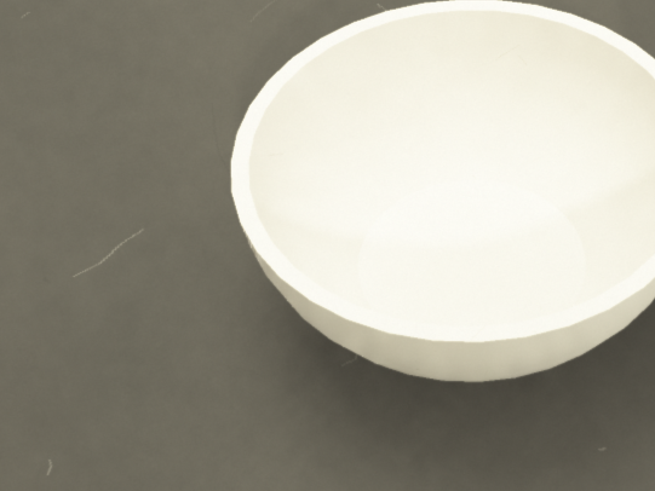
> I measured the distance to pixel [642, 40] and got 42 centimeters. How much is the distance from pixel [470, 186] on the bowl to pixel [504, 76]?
About 2.9 centimeters.
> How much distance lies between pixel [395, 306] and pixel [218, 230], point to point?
About 5.6 centimeters.
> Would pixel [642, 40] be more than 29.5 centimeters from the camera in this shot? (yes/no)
Yes.
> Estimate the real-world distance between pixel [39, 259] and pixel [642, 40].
About 17.7 centimeters.
